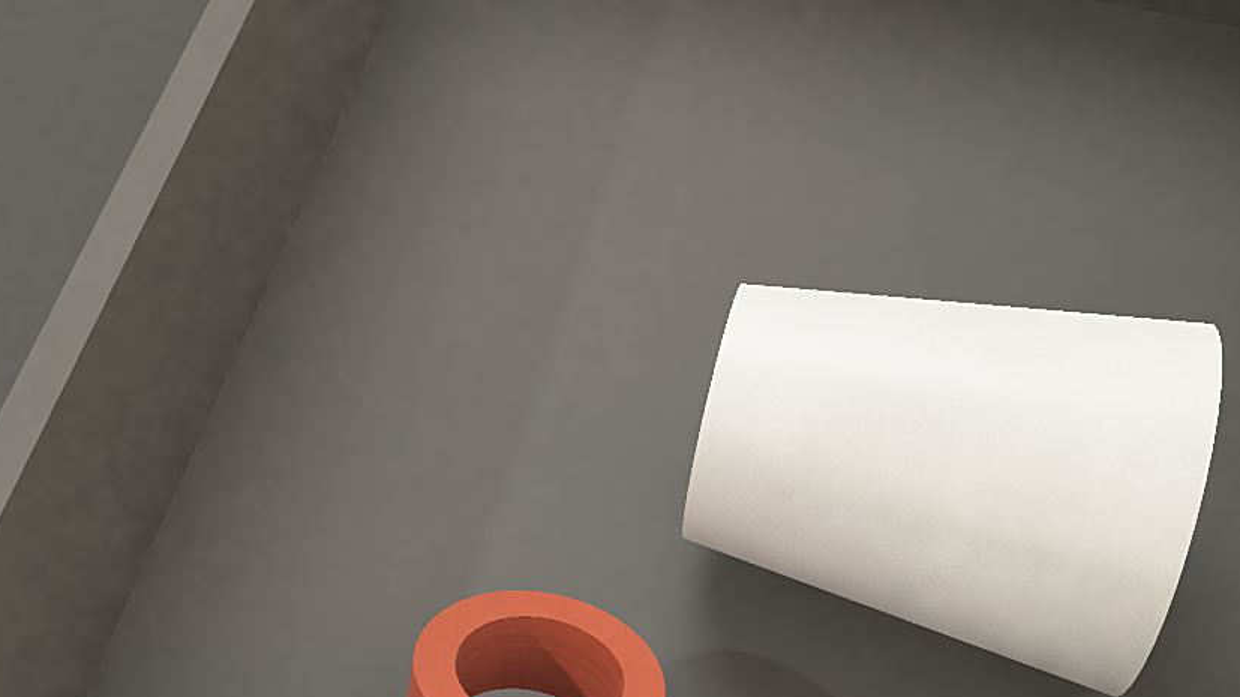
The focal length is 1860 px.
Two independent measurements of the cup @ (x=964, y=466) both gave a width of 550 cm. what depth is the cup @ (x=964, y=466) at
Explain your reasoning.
550 cm can't be right, so I'll go by the picture.
Real size ≈ 6.2 cm
Edges: (911, 620), (990, 306)
Apparent size = √((990 - 911)² + (620 - 306)²) = 324 px
Depth = focal length · real size / apparent size = 1860 · 6.2 / 324 = 35.6 cm
